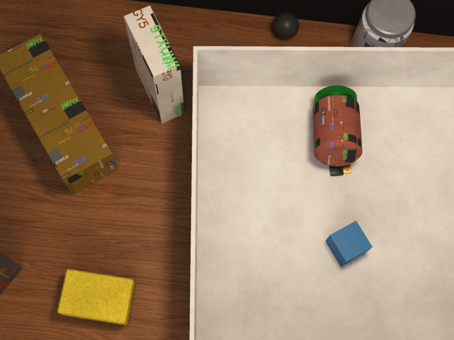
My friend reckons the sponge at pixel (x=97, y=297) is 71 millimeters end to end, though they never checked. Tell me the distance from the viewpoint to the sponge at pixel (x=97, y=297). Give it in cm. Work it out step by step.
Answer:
Physical size ≈ 9.2 cm
Edge pixels: (61, 291), (131, 302)
Size in the image = √((131 - 61)² + (302 - 291)²) = 71 px
Focal length ≈ 720 px
Depth = focal length · physical size / size in the image = 720 · 9.2 / 71 = 93.3 cm
